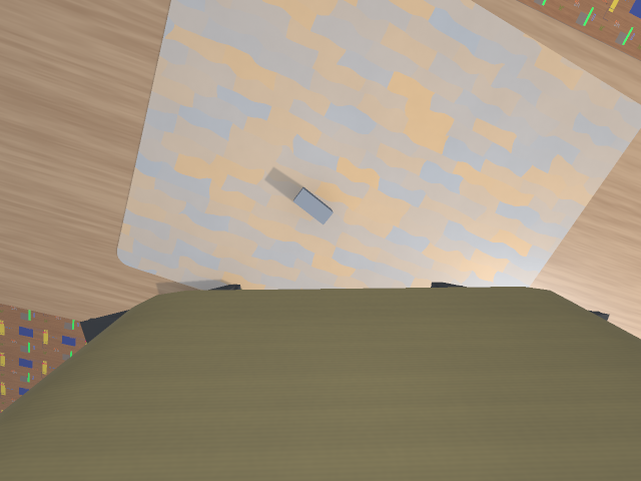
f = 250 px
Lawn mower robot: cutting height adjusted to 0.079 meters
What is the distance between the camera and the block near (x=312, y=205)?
It's roughly 0.288 meters from the lens.
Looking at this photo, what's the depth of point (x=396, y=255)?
I'd say 0.34 meters.
